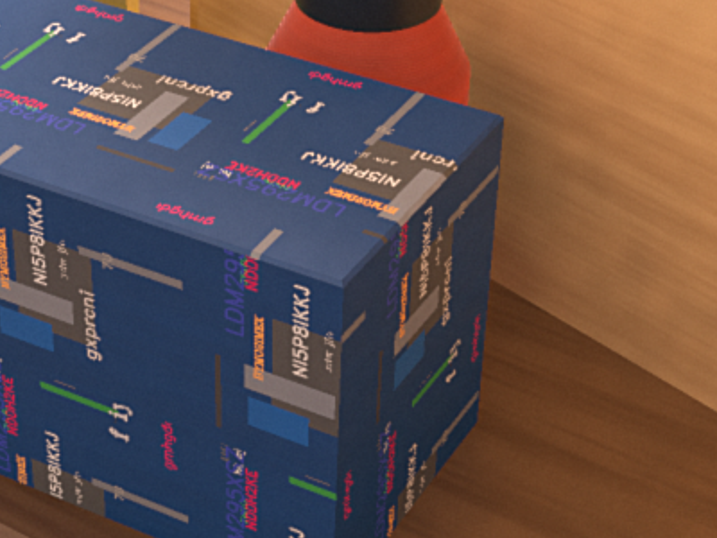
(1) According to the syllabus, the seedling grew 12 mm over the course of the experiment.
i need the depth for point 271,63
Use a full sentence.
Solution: The depth of point 271,63 is 380 mm.
